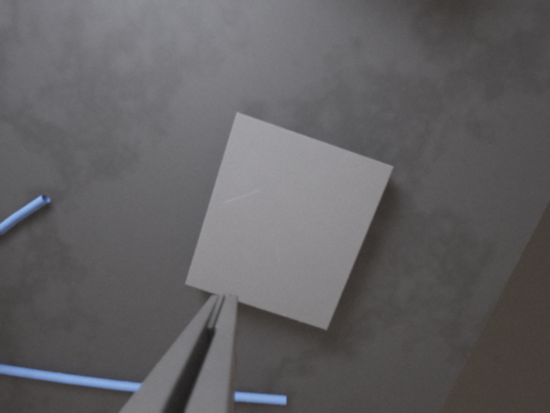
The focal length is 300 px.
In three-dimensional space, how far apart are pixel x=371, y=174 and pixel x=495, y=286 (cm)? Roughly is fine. 14
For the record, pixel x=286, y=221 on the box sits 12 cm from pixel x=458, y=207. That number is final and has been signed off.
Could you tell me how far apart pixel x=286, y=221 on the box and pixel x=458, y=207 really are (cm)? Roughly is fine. 12
